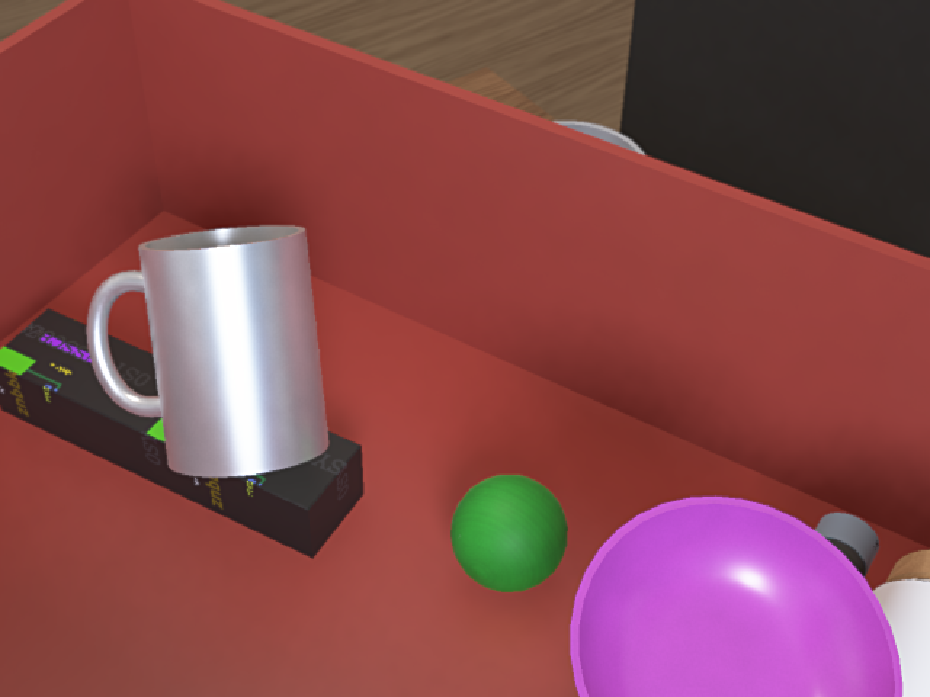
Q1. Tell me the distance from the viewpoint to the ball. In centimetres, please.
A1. 65.5 cm

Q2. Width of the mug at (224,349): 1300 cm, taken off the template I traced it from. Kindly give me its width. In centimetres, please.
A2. It looks closer to 11.2 cm, so I'd double-check that 1300 cm.

